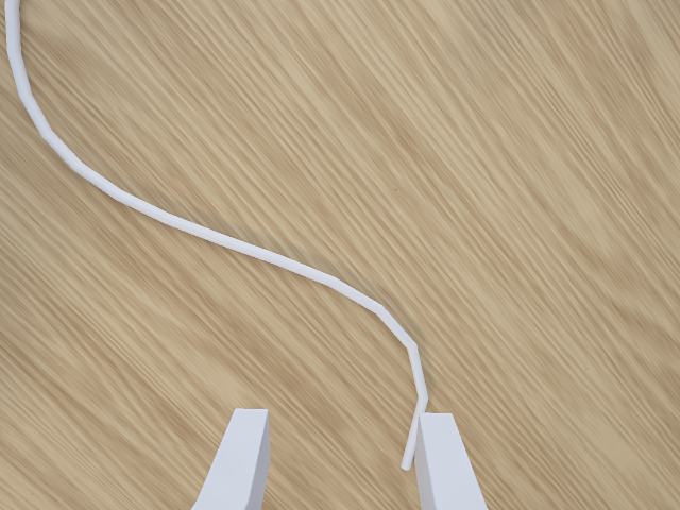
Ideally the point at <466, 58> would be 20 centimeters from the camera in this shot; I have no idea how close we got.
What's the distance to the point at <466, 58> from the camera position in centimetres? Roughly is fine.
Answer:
17 centimeters.
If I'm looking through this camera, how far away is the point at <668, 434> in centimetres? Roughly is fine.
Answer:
21 centimeters.
